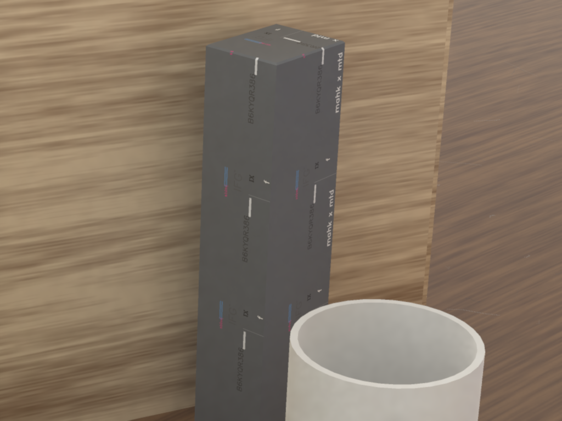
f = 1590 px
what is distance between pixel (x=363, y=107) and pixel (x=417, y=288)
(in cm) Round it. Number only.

11

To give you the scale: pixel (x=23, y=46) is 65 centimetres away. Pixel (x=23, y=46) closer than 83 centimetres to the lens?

Yes

